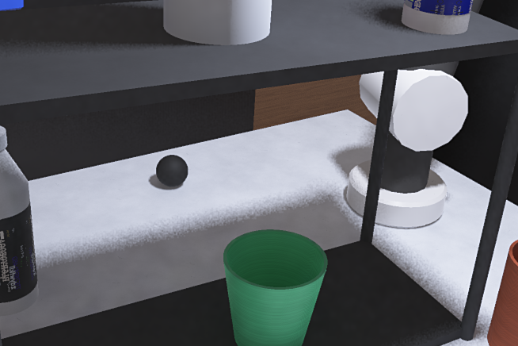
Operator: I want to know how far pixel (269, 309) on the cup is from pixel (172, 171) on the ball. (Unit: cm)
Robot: 33.8 cm
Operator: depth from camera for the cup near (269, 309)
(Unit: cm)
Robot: 61.6 cm
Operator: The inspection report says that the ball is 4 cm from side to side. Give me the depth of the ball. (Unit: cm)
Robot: 91.8 cm
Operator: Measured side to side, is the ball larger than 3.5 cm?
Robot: Yes
